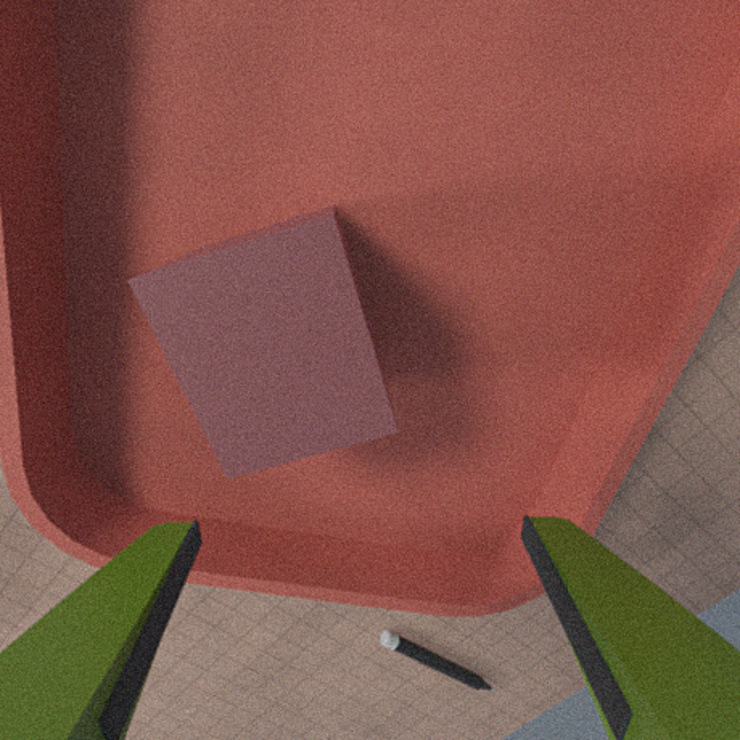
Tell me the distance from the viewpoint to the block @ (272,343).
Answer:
120 mm
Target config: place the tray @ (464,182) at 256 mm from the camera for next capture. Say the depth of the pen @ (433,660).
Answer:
265 mm
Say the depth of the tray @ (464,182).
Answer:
174 mm
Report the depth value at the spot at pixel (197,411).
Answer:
126 mm
